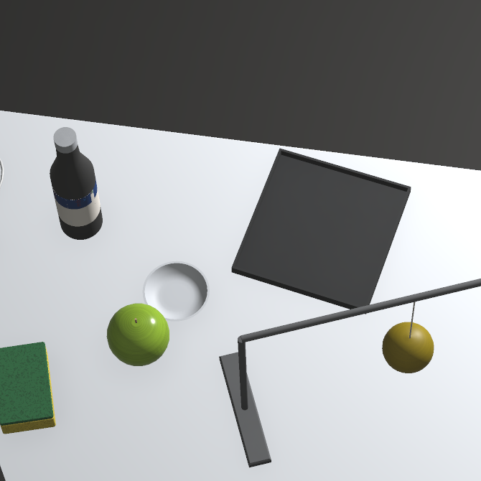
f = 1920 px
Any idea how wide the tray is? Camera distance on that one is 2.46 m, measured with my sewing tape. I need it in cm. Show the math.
Depth ≈ 246.0 cm, as given
Edges: (255, 208), (388, 250)
Span in pixels = √((388 - 255)² + (250 - 208)²) = 139 px
Physical span = depth · span in pixels / focal length = 246.0 · 139 / 1920 = 17.8 cm
